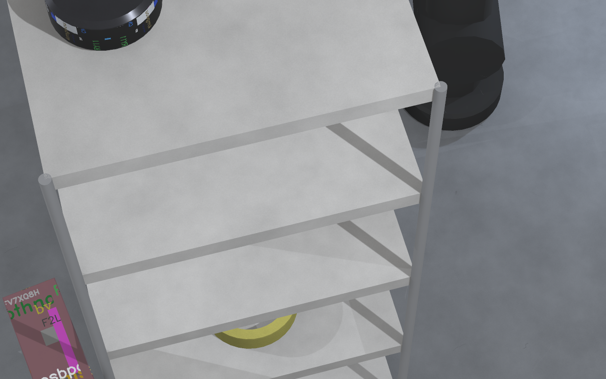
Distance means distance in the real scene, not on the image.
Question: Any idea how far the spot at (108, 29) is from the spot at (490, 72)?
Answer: 0.741m

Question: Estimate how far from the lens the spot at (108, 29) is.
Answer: 1.069m

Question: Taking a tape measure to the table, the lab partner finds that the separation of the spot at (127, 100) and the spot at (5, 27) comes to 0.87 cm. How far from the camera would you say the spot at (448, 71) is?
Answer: 1.715m

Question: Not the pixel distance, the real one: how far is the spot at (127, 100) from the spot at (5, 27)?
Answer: I think there's been a mix-up: it looks like 0.866m, not 0.87 cm.

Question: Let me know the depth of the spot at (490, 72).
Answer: 1.72m

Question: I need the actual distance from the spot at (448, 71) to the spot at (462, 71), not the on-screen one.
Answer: 0.017m

